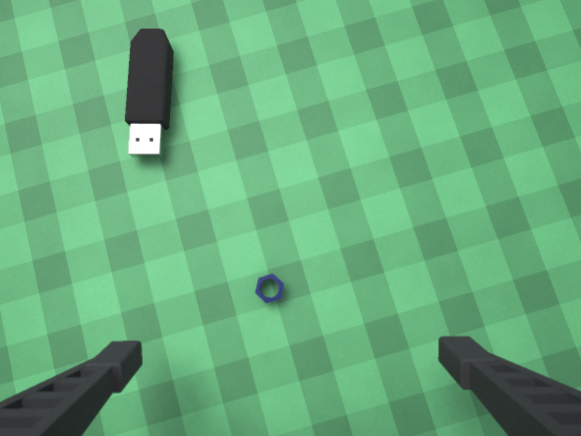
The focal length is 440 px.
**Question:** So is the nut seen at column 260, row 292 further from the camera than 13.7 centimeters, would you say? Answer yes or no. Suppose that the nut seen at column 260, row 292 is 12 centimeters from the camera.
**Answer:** no

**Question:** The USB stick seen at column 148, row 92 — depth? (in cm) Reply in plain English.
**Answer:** The depth is 12.4 centimeters.

